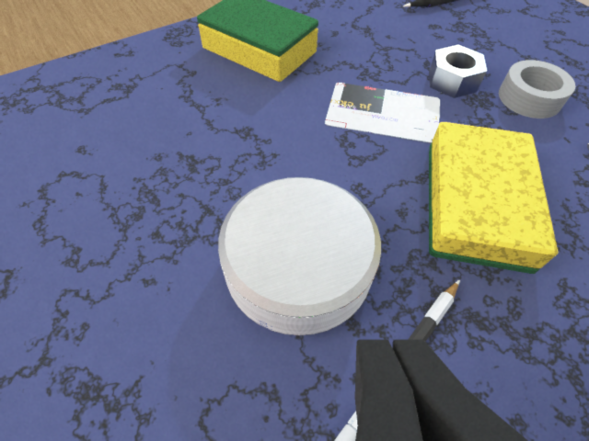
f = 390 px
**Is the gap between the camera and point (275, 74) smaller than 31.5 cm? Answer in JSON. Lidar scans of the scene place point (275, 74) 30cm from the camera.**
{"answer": true}

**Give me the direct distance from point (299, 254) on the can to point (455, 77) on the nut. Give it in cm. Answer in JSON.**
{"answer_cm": 19.9}

